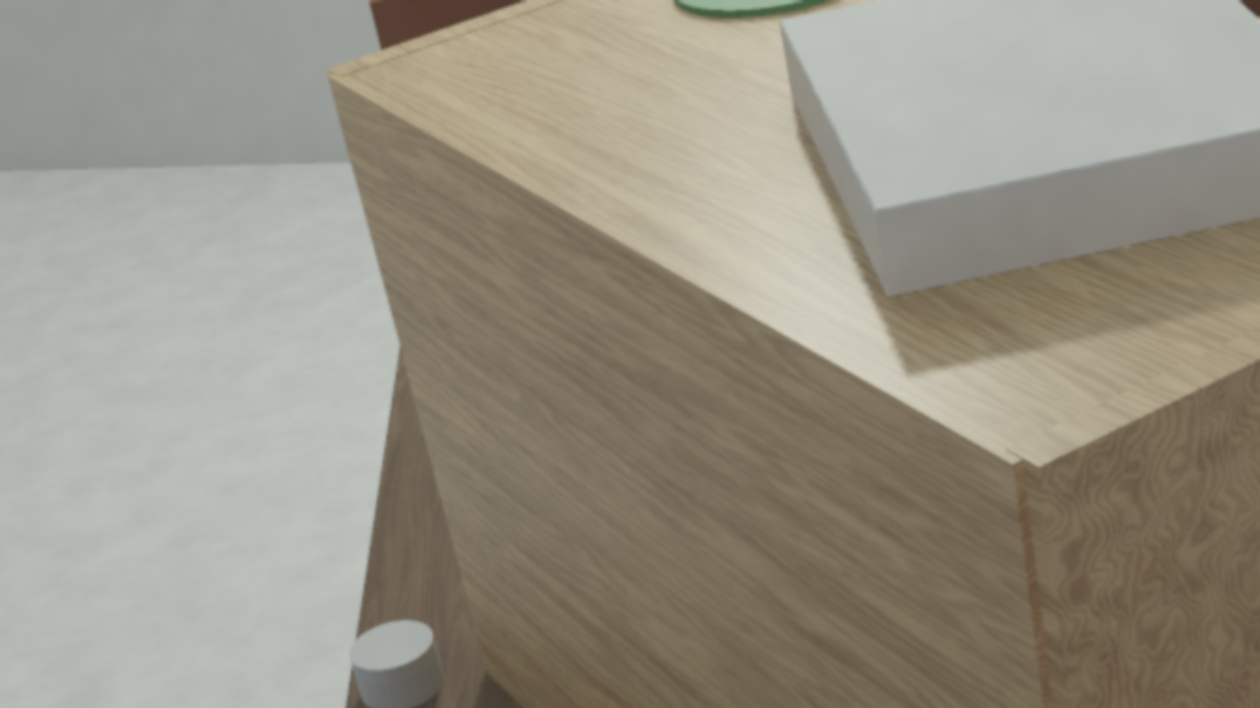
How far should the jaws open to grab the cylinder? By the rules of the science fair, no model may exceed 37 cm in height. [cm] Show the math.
Depth ≈ 118.0 cm
Endpoints: (356, 678), (436, 654)
Size in pixels = sqrt((436 - 356)^2 + (678 - 654)^2) = 84 px
Focal length ≈ 2310 px
Actual size = depth * size in pixels / focal length = 118.0 * 84 / 2310 = 4.3 cm
